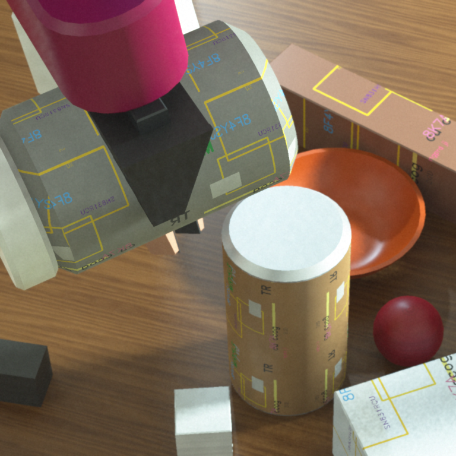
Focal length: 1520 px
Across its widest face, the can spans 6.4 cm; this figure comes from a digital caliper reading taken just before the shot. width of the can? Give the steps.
Actual span ~ 6.4 cm (given)
No estimate is needed, so the answer is 6.4 cm.
